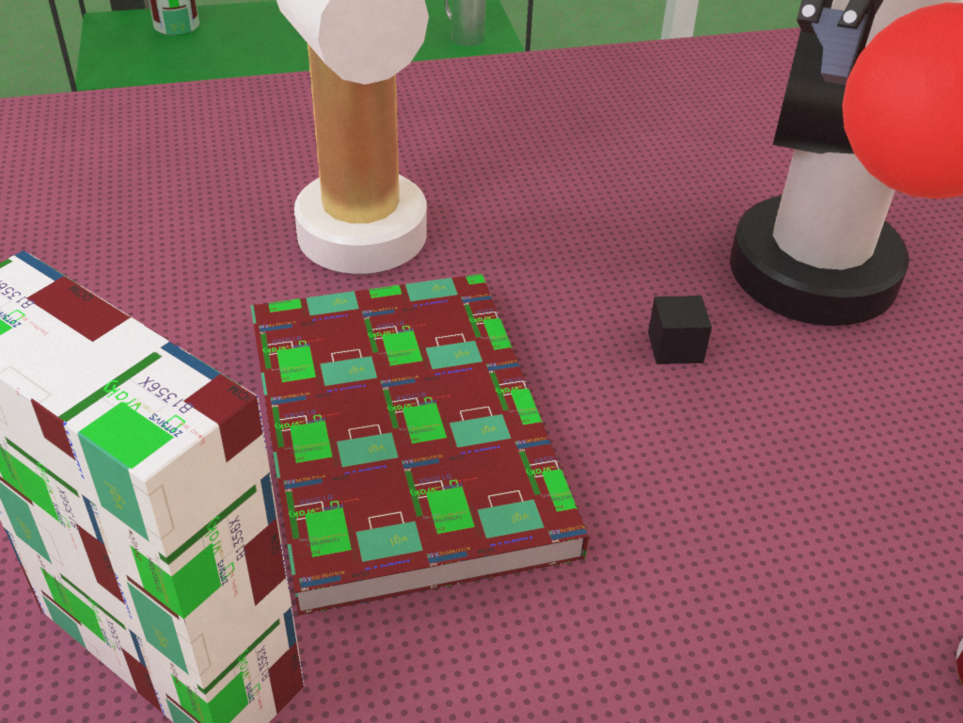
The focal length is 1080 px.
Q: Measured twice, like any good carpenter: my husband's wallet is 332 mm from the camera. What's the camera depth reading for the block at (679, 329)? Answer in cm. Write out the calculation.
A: Physical size ≈ 4.7 cm
Opposite edges: (648, 329), (711, 329)
Size in the image = 711 - 648 = 63 px
Distance from the camera = focal length · physical size / size in the image = 1080 · 4.7 / 63 = 80.6 cm
